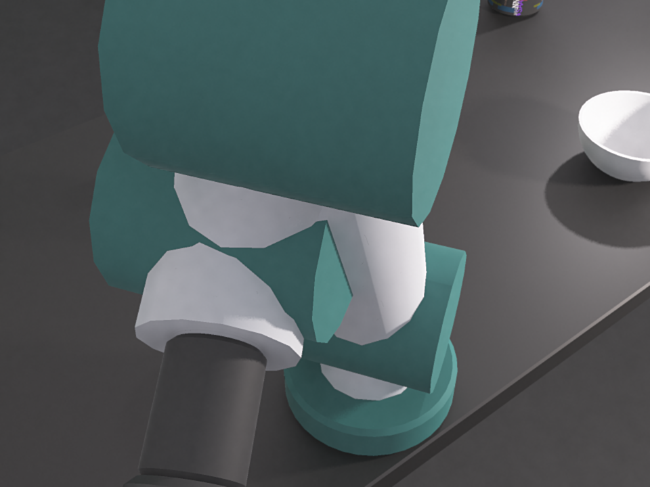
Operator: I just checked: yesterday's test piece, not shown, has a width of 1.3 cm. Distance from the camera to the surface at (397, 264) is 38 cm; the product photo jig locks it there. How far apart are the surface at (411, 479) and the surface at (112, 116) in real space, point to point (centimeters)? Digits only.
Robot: 109.1
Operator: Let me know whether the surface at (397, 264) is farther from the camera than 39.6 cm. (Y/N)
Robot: N
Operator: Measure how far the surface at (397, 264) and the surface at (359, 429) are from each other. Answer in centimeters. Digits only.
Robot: 18.4
